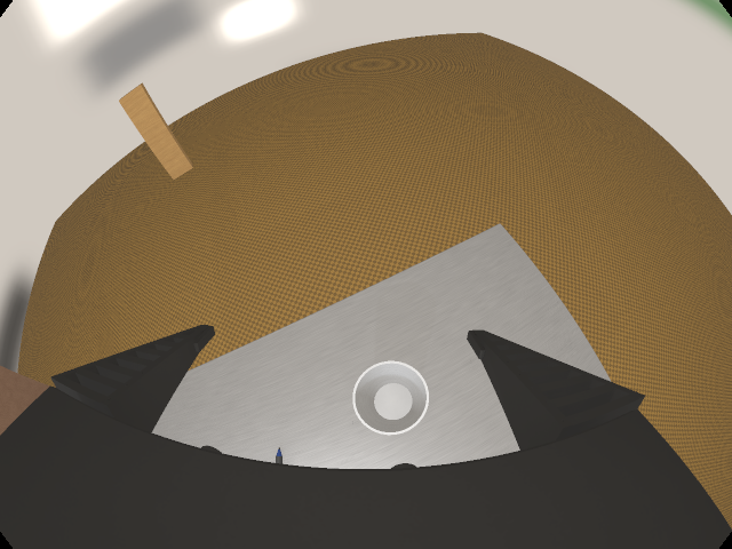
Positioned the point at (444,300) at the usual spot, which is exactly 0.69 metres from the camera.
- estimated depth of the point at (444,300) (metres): 0.69
